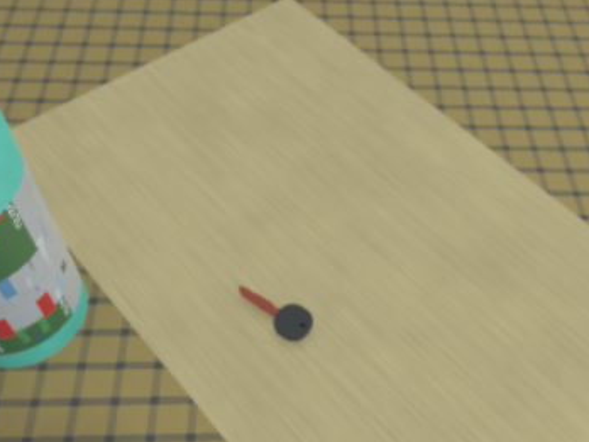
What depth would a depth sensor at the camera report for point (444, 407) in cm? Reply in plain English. Roughly 33.5 centimetres.
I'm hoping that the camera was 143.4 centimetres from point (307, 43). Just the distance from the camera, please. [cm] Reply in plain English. About 50.9 centimetres.
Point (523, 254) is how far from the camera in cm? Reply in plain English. Estimated at 39.4 centimetres.
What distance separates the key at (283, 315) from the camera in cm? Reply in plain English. It's roughly 36.3 centimetres from the lens.
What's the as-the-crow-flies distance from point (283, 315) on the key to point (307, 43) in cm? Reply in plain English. That's roughly 23.6 centimetres.
